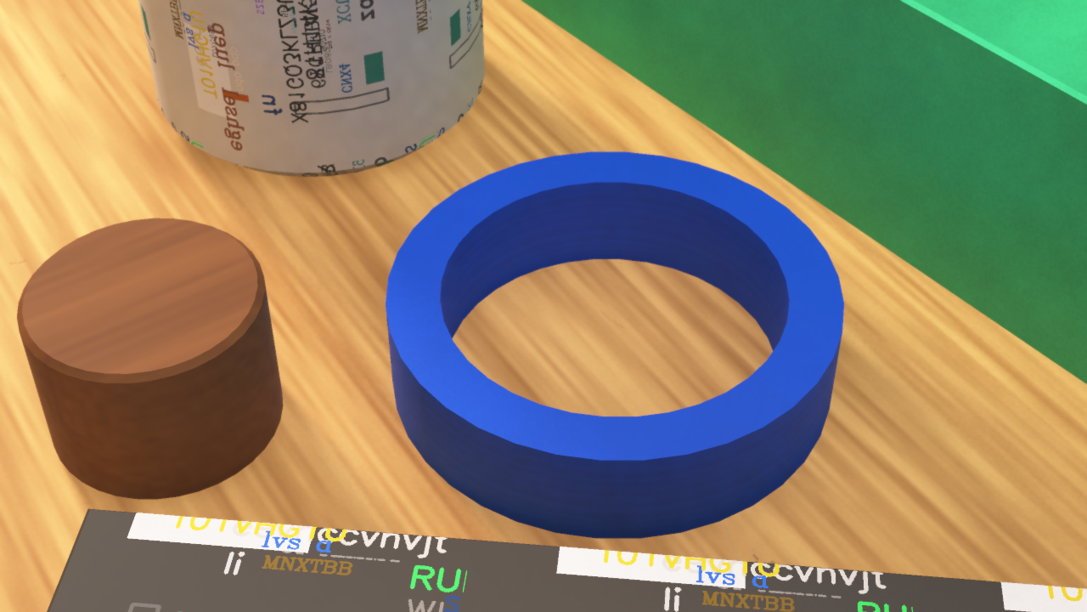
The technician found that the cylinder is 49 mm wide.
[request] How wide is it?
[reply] 49 mm, going by the figure you gave.
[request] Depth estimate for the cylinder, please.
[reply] It's 326 mm away.
